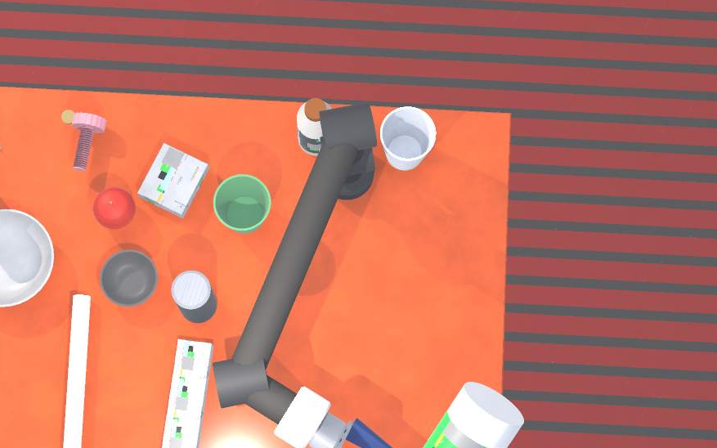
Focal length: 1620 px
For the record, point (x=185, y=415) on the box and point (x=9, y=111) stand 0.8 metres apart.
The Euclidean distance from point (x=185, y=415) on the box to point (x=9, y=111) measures 0.8 metres.
